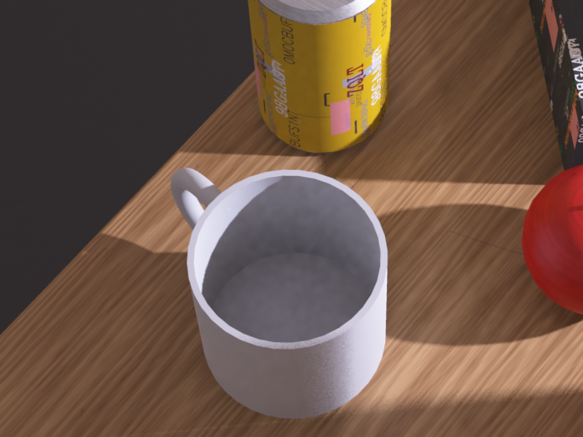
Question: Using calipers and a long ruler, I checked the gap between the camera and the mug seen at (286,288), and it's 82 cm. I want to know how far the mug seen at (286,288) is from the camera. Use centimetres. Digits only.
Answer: 82

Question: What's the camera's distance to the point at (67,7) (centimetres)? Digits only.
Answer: 173.5

